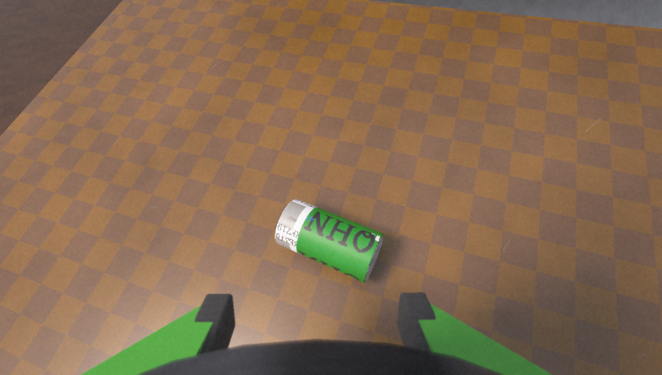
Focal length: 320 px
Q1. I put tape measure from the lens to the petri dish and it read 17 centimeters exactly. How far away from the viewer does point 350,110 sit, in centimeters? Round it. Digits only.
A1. 22

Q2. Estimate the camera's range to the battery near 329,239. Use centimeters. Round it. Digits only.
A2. 15

